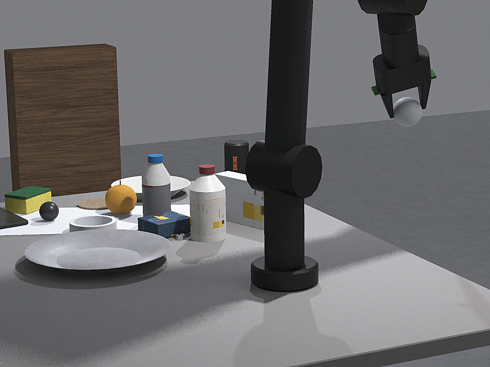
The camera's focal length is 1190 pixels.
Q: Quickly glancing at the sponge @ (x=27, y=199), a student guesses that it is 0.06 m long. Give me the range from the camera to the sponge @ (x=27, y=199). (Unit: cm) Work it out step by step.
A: Real size ≈ 10.3 cm
Edges: (5, 207), (51, 192)
Apparent size = √((51 - 5)² + (207 - 192)²) = 48 px
Depth = focal length × real size / apparent size = 1190 × 10.3 / 48 = 255.4 cm
